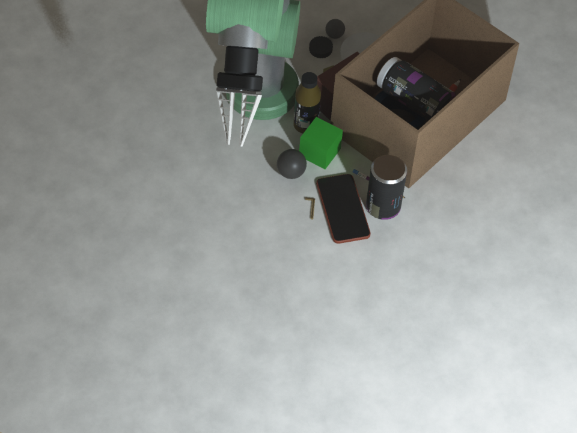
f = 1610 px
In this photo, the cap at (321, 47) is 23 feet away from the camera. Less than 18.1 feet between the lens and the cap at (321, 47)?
Nope.
